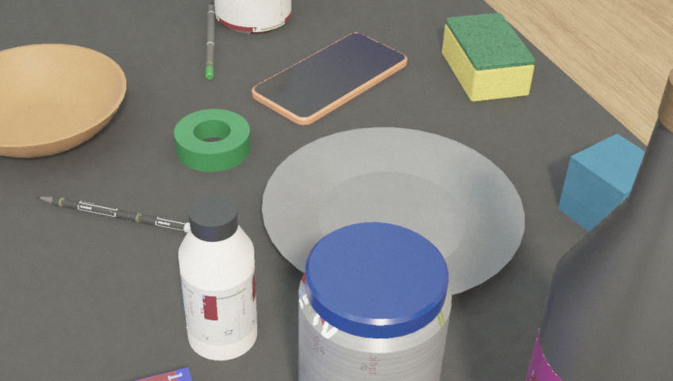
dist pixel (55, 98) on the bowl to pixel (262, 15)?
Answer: ~22.3 centimetres
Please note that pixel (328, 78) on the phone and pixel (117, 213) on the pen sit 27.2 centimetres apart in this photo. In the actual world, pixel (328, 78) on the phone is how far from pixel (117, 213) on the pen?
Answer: 27.2 centimetres
